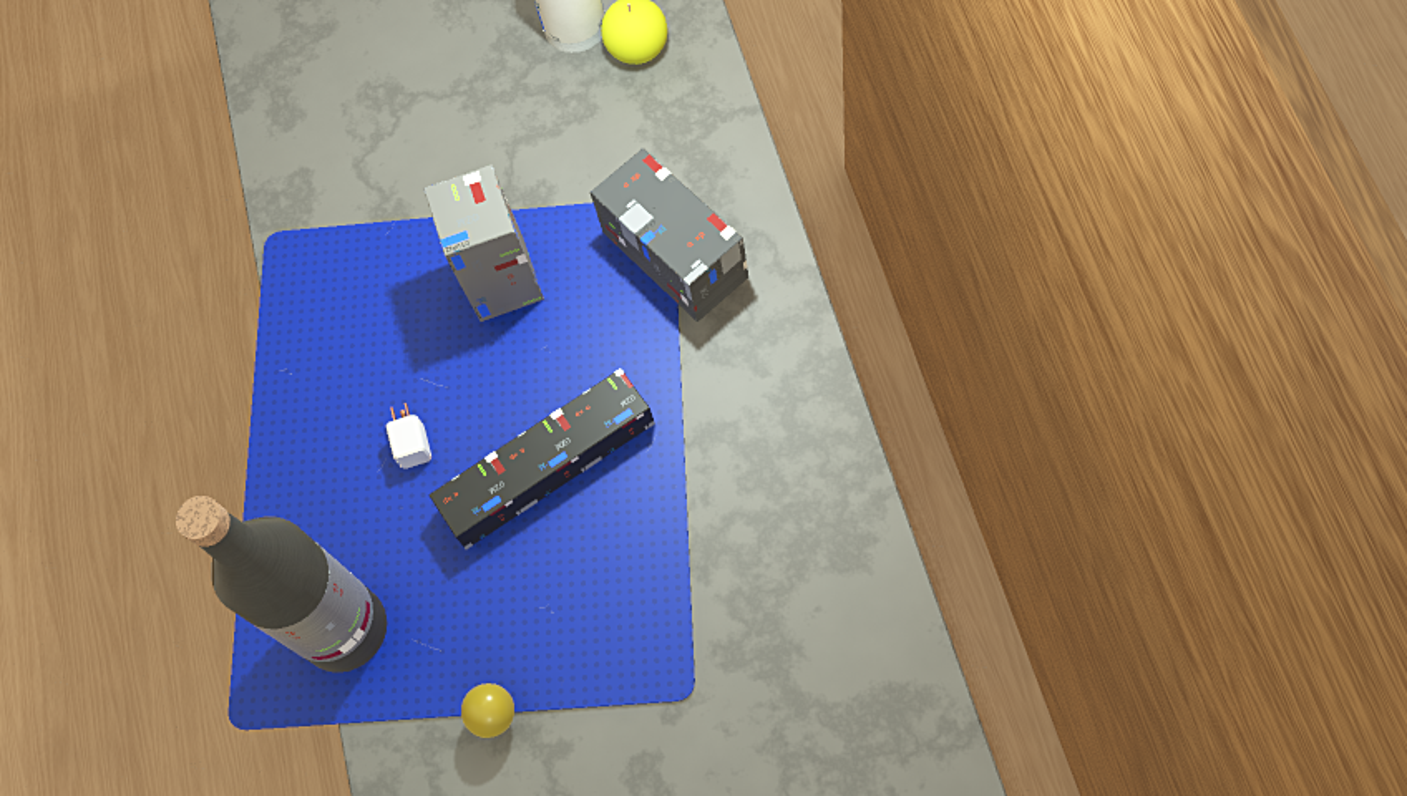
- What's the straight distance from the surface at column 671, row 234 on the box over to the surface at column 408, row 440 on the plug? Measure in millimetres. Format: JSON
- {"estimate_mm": 287}
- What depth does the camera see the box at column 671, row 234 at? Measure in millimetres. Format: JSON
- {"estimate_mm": 1291}
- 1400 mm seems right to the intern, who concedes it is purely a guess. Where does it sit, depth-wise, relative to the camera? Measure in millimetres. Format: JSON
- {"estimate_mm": 1291}
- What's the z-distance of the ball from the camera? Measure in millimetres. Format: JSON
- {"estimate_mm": 1180}
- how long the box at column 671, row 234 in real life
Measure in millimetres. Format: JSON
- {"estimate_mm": 148}
